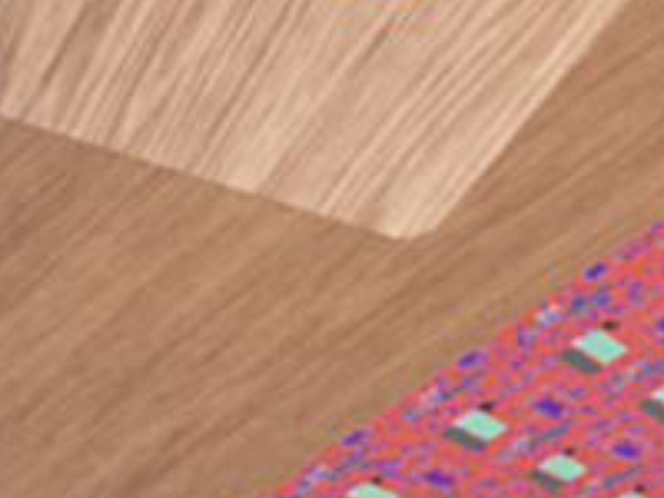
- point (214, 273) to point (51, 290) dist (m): 0.04
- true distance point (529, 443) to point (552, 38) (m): 1.7
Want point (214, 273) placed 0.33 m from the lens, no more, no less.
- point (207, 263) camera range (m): 0.32
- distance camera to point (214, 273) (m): 0.32
